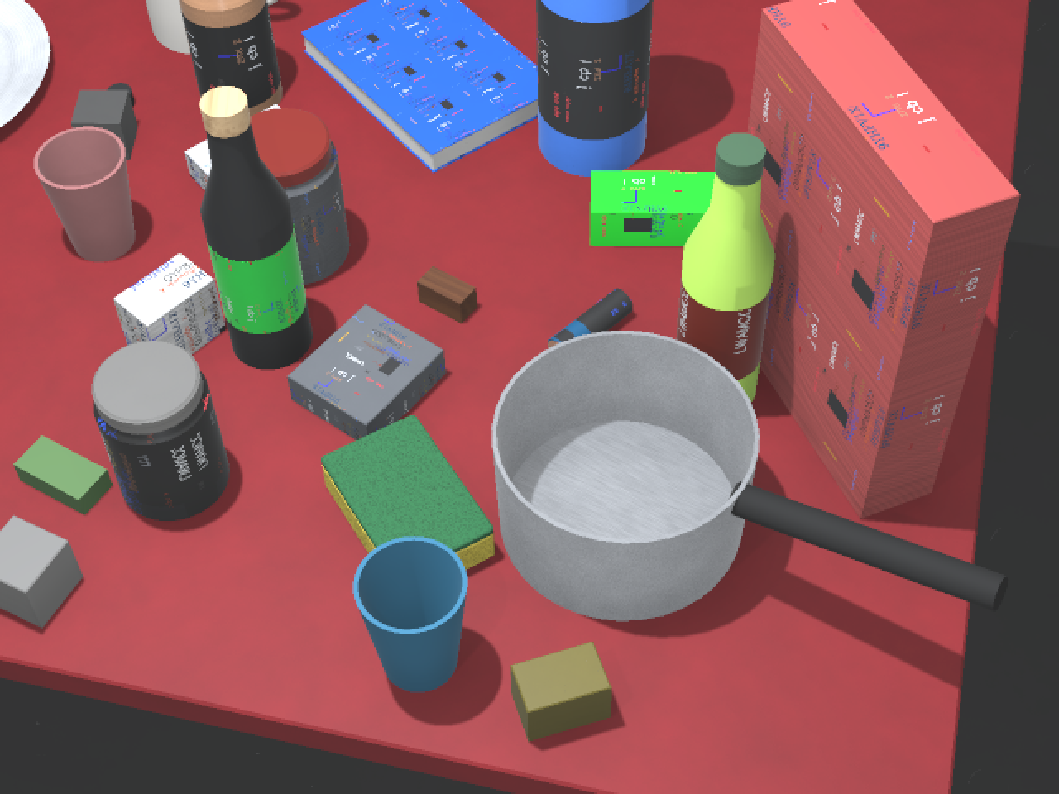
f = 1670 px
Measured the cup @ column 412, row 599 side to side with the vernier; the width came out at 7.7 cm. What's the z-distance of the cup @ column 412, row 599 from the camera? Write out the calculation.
Real span ≈ 7.7 cm (as stated)
Edge pixels: (357, 606), (462, 620)
Apparent span = √((462 − 357)² + (620 − 606)²) = 106 px
Depth = focal length × real span / apparent span = 1670 × 7.7 / 106 = 121.3 cm
